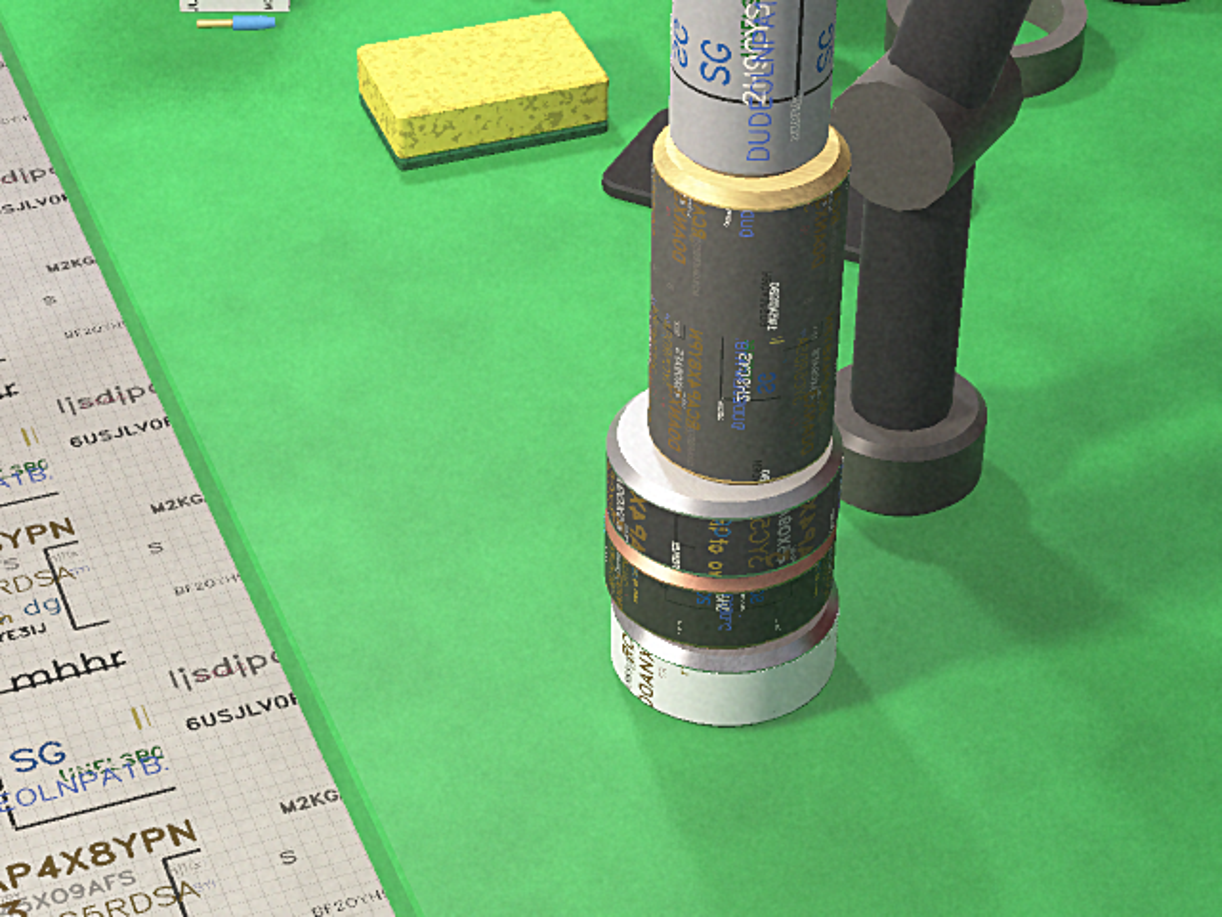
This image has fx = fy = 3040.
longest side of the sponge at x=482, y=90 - 11.4 centimeters
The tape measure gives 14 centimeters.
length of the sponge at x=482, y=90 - 14 centimeters
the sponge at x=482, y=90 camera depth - 173.4 centimeters
